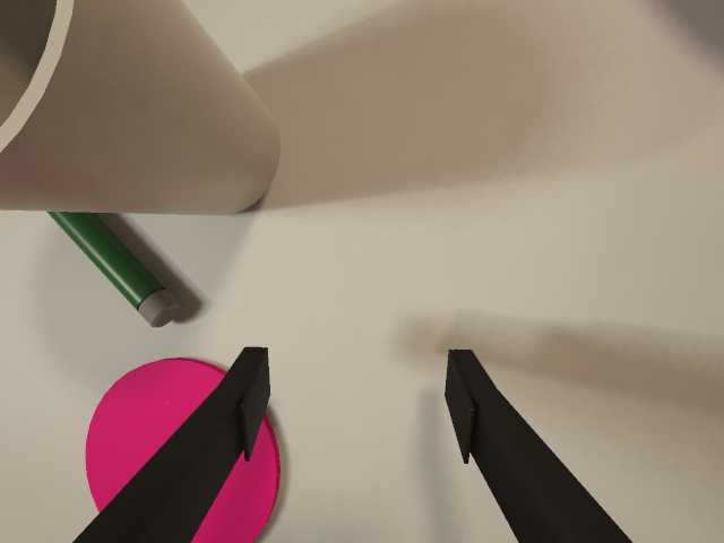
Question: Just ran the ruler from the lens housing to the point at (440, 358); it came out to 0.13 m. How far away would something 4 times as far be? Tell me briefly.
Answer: That would be 0.52 m.

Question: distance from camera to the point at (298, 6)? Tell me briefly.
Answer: 0.138 m.

